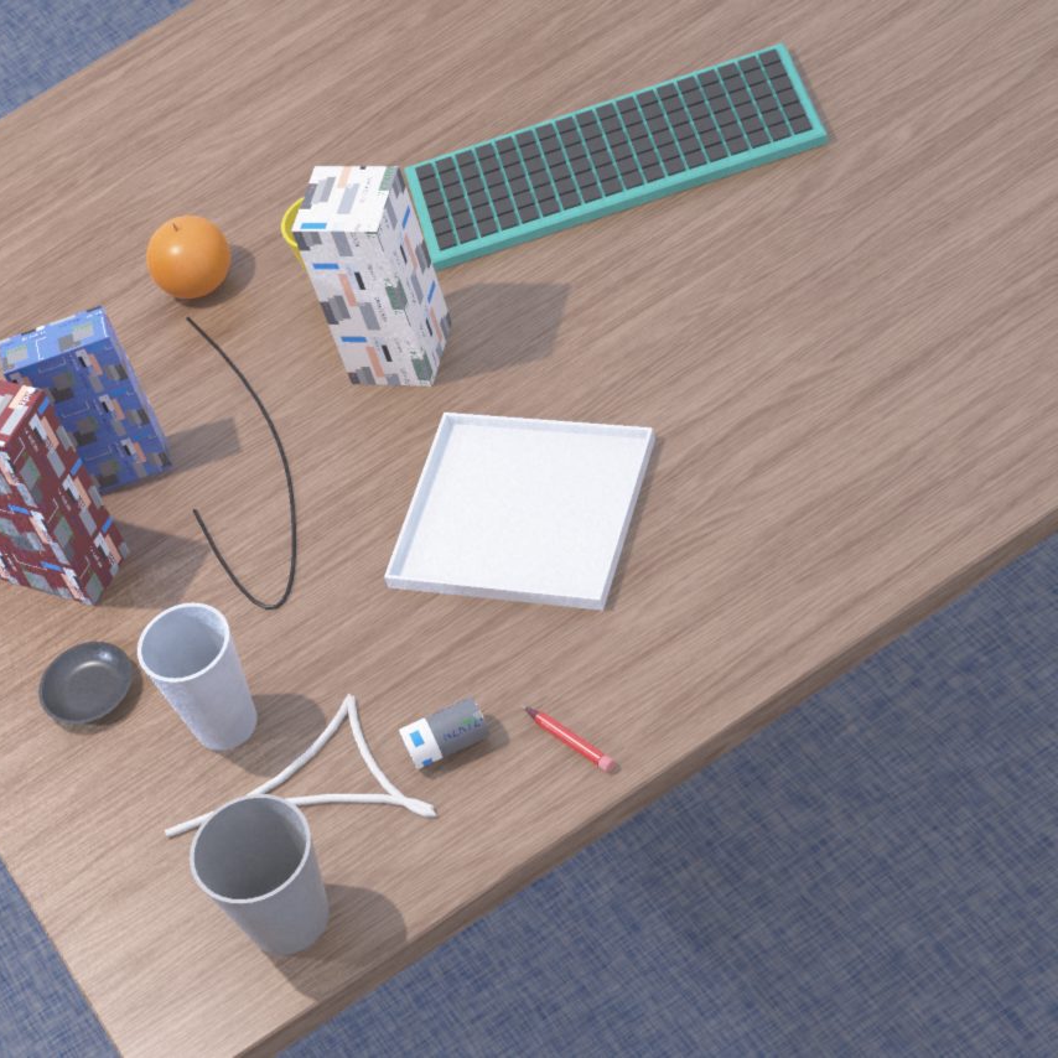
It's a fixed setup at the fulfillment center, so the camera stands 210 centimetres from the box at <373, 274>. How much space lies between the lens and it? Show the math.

Distance ≈ 210.0 cm (from the question)
Answer: 210.0 cm
